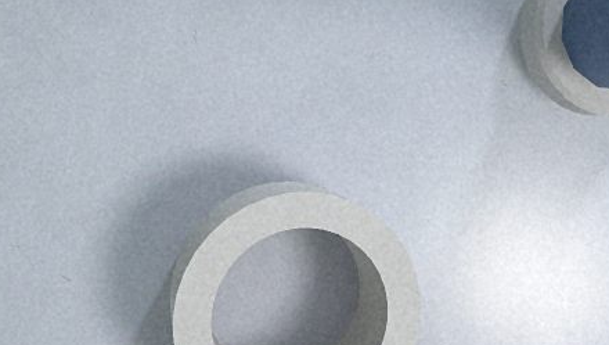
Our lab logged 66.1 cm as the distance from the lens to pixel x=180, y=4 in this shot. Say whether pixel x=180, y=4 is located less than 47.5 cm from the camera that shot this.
no

